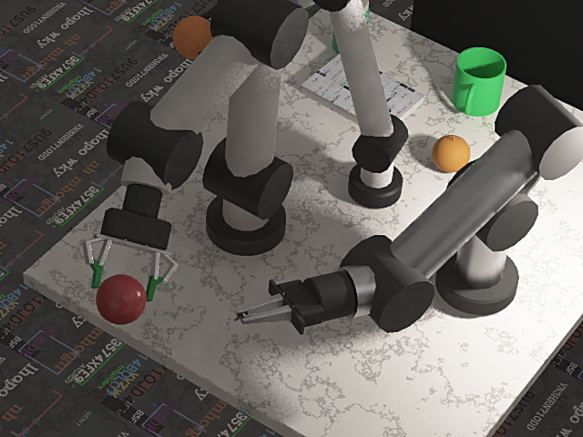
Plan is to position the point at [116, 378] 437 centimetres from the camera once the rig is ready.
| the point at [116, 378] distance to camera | 384 centimetres |
